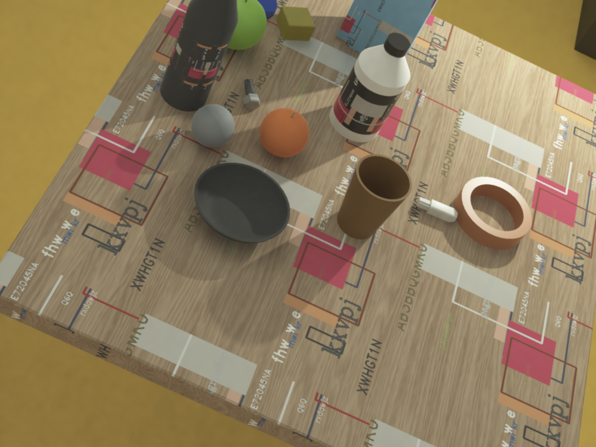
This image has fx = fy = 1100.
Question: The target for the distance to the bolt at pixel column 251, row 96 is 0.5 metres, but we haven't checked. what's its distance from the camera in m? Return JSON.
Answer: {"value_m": 1.4}

